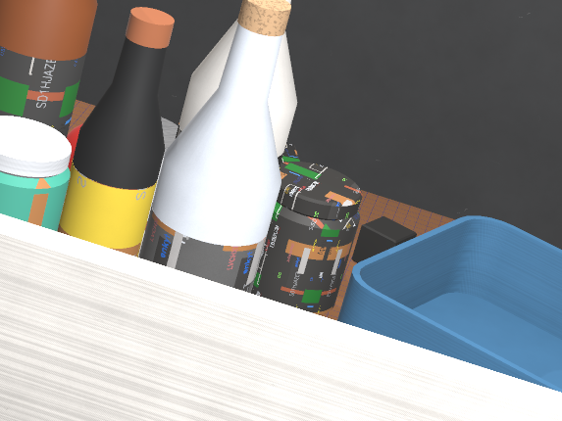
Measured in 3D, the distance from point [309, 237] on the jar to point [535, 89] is 1.6 feet.
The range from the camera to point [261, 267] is 5.4 feet.
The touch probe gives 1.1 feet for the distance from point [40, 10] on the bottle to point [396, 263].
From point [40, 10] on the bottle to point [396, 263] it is 1.1 feet.
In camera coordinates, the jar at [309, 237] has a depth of 5.5 feet.
